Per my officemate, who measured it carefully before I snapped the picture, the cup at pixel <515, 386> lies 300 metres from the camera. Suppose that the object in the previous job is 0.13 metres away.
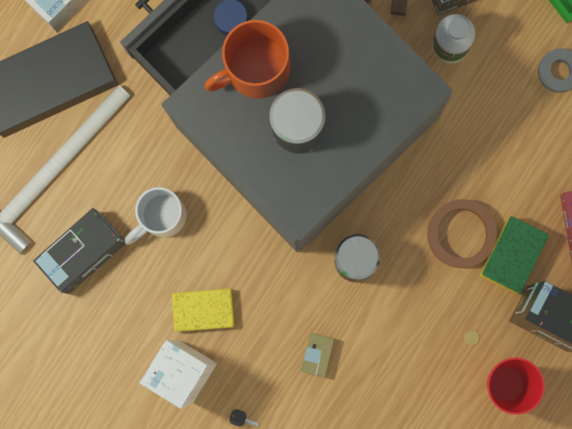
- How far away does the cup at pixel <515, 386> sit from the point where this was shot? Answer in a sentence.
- That 300 metres doesn't fit this picture. I'd estimate 2.18 metres.
